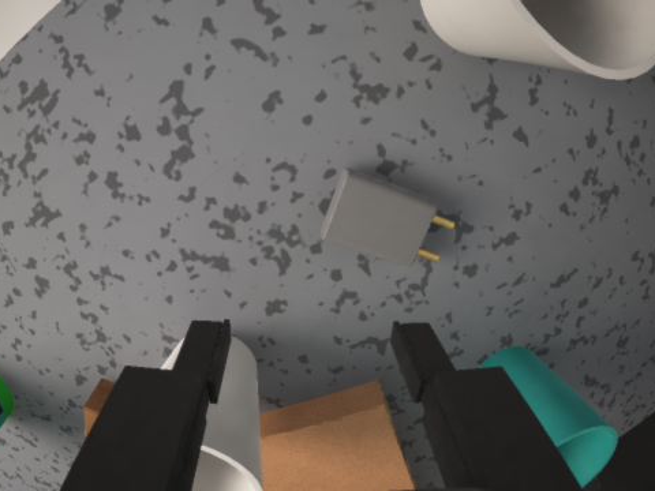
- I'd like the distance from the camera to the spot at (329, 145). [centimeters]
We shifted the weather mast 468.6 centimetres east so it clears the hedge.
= 18.6
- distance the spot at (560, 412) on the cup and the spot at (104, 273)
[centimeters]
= 26.1
